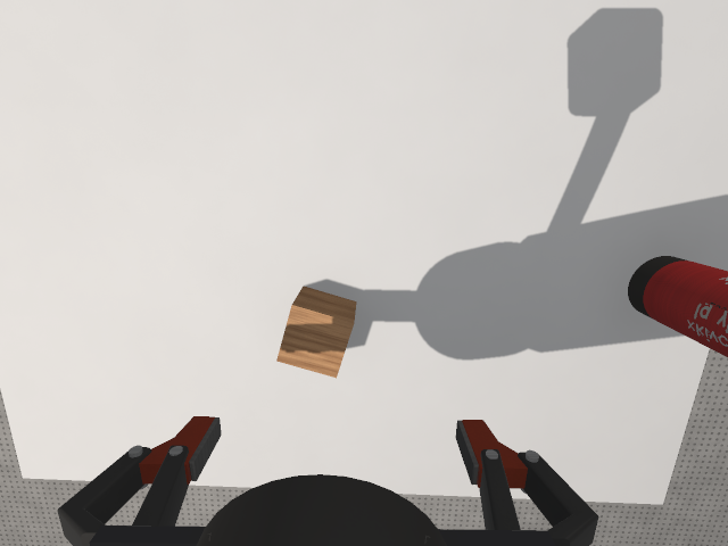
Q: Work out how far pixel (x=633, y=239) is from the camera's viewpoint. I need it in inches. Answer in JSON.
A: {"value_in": 9.6}
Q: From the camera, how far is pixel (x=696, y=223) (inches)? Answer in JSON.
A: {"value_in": 9.4}
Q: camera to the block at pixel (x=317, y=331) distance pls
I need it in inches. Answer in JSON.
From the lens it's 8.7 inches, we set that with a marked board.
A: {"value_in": 8.7}
